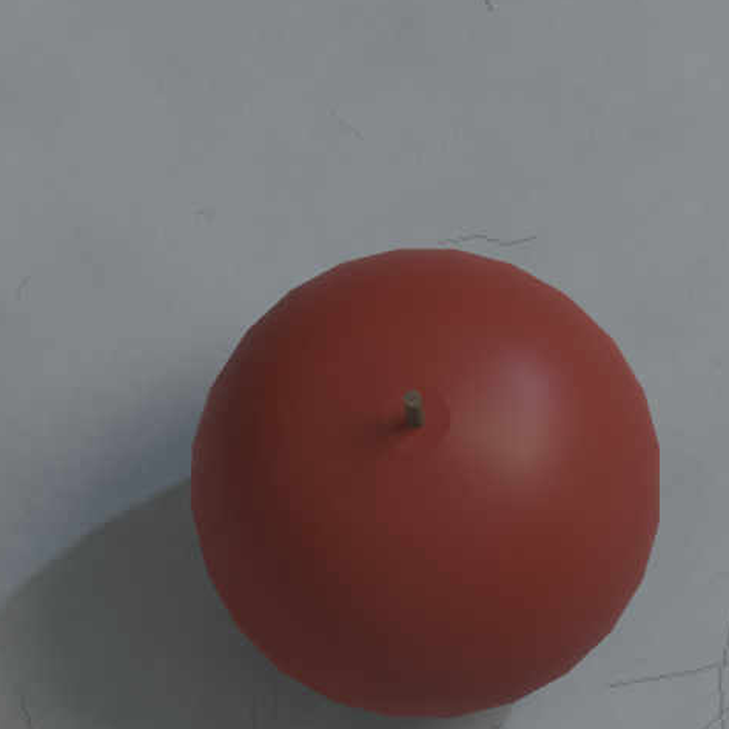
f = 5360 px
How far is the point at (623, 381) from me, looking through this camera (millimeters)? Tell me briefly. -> Estimated at 789 mm.
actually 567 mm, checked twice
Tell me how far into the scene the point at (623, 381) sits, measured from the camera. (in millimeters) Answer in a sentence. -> The answer is 567 mm.
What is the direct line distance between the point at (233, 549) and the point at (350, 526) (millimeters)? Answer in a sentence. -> I get 16 mm.
